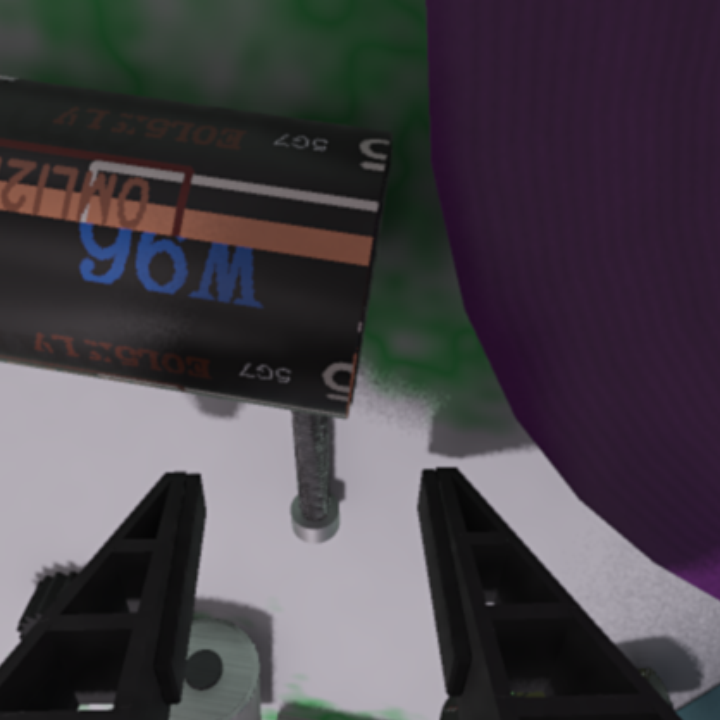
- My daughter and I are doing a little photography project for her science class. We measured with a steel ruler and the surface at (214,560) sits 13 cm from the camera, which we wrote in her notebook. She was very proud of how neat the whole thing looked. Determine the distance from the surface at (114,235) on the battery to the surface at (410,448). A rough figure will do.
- Straight line: 6 cm.
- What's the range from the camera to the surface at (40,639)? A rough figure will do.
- That's 7 cm.
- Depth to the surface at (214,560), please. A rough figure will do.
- Using the given value, 13 cm.
